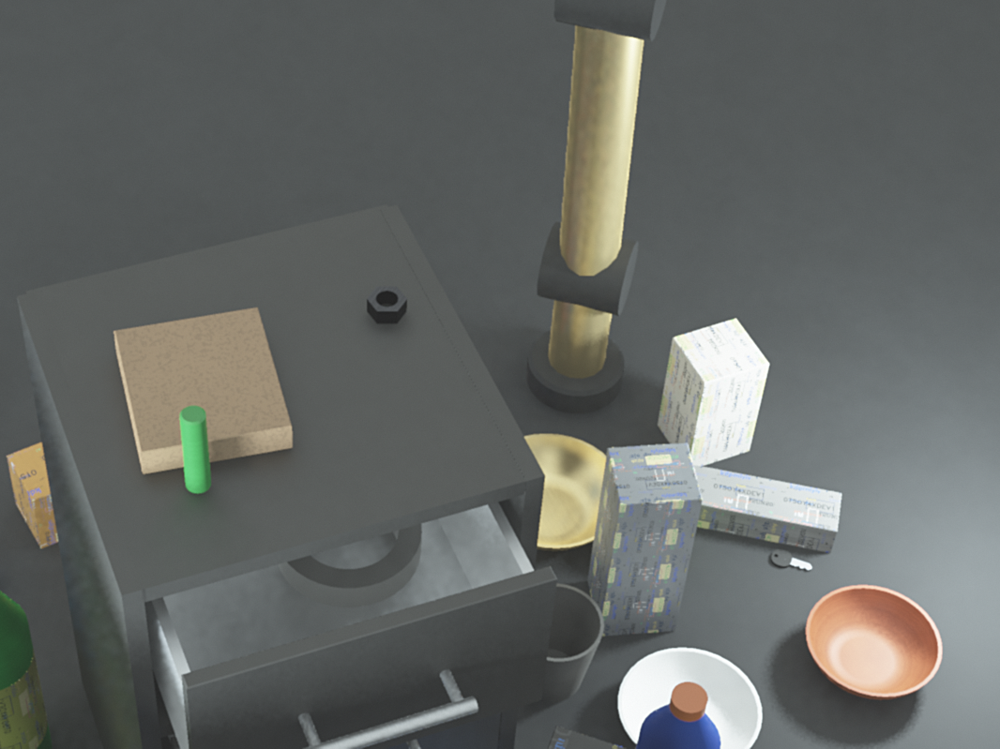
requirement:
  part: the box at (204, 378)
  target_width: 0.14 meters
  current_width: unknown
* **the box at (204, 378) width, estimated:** 0.1 meters
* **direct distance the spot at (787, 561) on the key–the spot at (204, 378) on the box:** 0.78 meters
